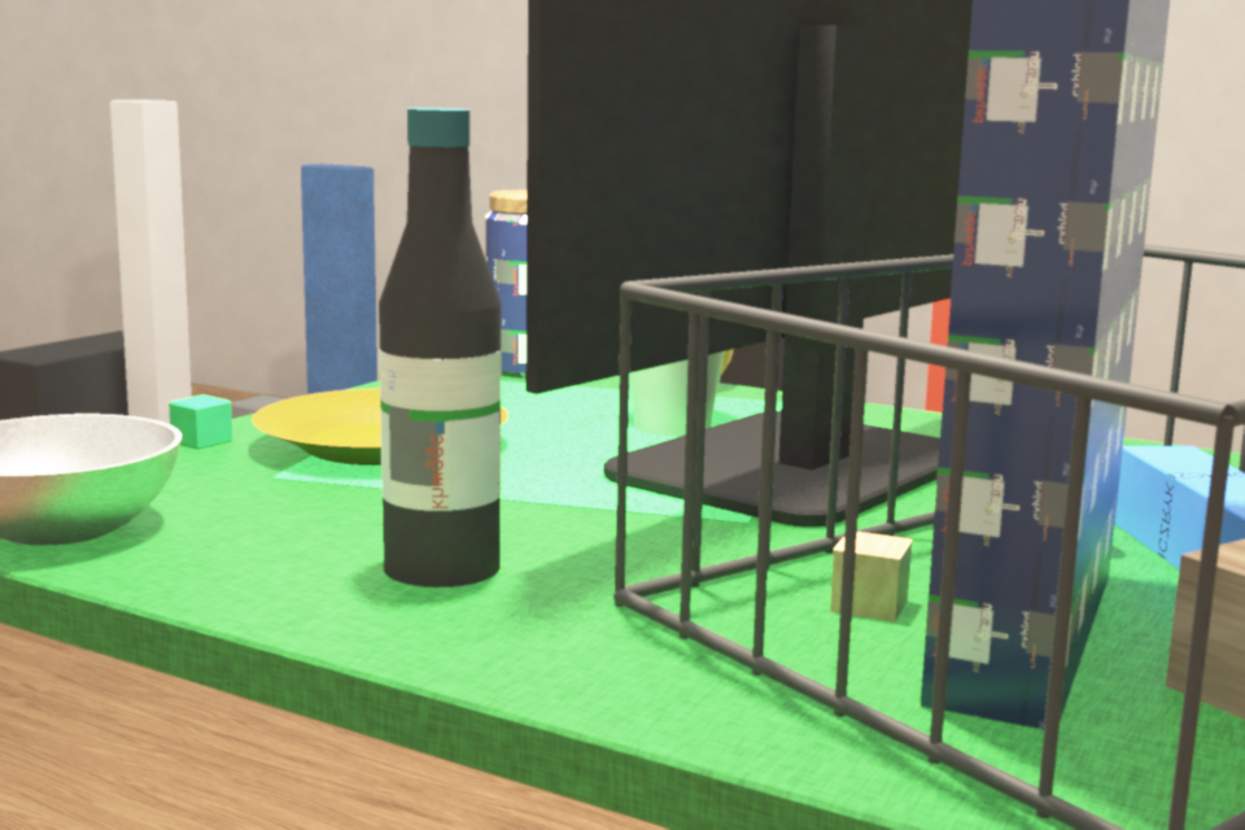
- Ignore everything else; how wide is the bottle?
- about 5.8 cm
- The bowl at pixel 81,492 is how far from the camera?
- about 71.8 cm
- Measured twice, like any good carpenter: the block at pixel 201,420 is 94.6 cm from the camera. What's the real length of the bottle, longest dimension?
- about 23.1 cm
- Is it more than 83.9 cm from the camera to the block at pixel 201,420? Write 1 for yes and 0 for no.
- 1
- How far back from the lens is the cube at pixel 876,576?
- about 66.9 cm
